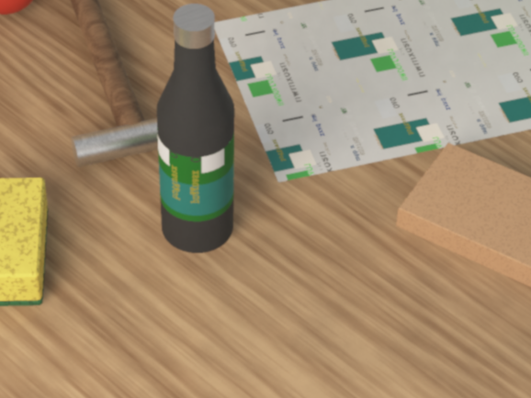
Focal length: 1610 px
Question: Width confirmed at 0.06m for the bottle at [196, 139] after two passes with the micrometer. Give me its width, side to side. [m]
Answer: 0.06m

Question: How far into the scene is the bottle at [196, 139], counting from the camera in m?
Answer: 1.25m

